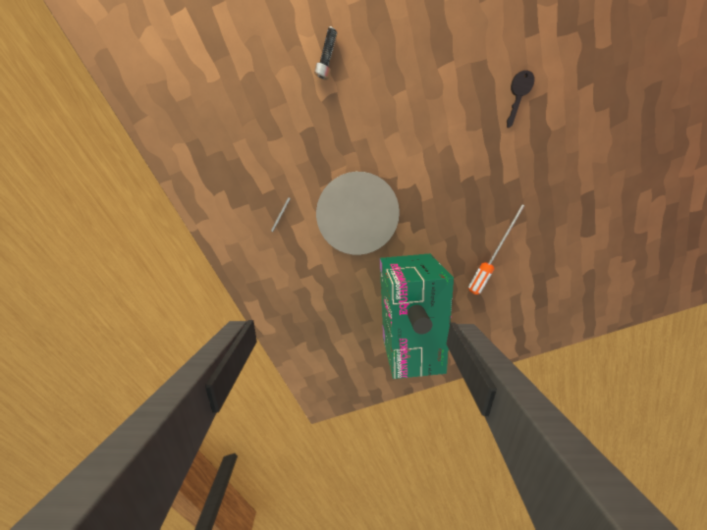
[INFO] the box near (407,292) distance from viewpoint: 27.9 centimetres
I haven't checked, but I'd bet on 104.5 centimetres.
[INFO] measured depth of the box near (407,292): 27.9 centimetres
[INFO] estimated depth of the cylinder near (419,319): 26.2 centimetres
